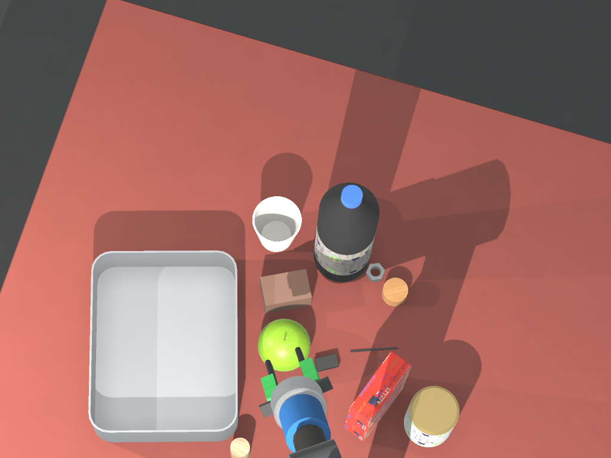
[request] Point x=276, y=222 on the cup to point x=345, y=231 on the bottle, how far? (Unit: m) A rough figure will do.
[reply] It's about 0.3 m.
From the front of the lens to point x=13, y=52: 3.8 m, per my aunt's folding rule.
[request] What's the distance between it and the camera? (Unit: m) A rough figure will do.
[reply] Depth: 3.8 m.
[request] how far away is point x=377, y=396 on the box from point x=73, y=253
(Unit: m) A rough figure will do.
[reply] 0.6 m
